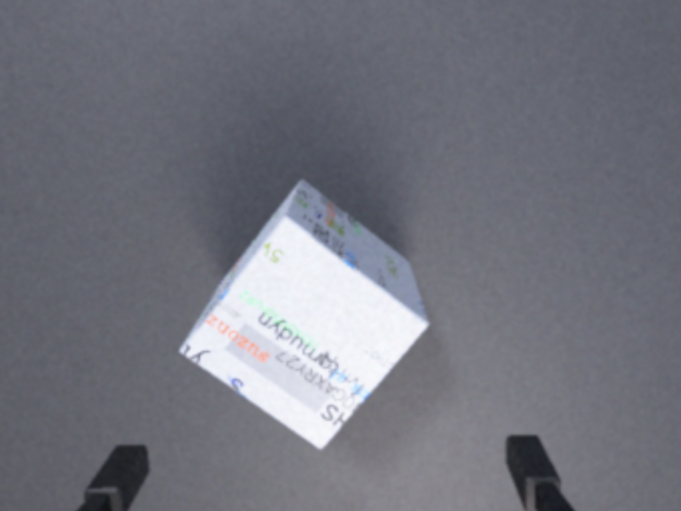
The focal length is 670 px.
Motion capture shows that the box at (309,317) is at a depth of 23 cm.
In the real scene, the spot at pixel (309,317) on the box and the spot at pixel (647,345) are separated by 18 cm, point to point.
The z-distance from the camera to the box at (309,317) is 23 cm.
